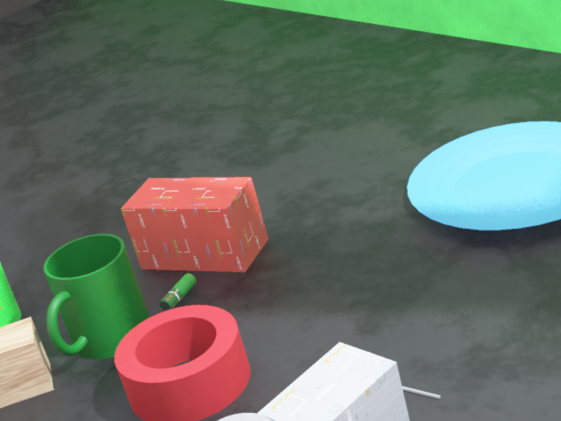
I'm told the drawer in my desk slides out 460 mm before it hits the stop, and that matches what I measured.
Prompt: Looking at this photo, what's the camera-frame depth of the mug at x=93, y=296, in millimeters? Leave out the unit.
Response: 1118

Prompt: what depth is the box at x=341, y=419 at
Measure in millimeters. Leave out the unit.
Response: 882

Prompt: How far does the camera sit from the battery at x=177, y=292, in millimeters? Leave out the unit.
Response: 1206

